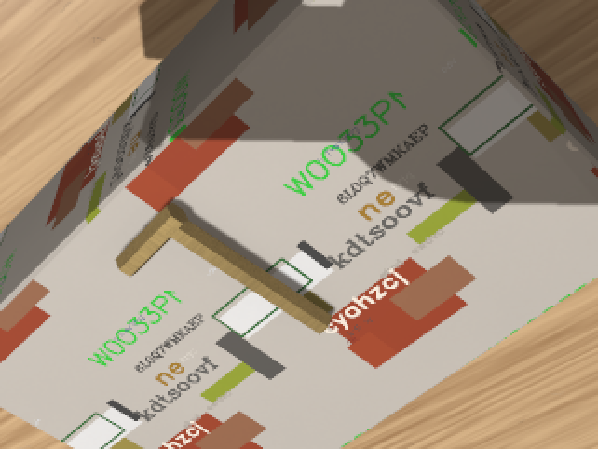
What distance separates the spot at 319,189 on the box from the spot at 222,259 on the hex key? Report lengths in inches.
Looks like 0.8 inches.
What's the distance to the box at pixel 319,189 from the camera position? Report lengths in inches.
Approximately 5.8 inches.
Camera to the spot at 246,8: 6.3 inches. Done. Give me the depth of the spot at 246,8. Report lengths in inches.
Depth: 6.3 inches.
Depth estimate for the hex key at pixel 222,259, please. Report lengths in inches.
It's 6.3 inches away.
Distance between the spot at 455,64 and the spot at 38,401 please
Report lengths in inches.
I get 4.5 inches.
